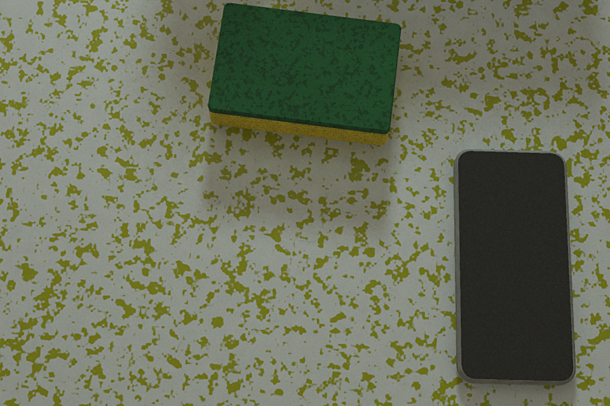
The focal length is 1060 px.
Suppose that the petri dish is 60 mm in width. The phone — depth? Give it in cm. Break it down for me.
Physical span ~ 7.1 cm
Opposite edges: (455, 268), (571, 266)
Span in the image = sqrt((571 - 455)**2 + (268 - 266)**2) = 116 px
Depth = focal length * physical span / span in the image = 1060 * 7.1 / 116 = 64.9 cm
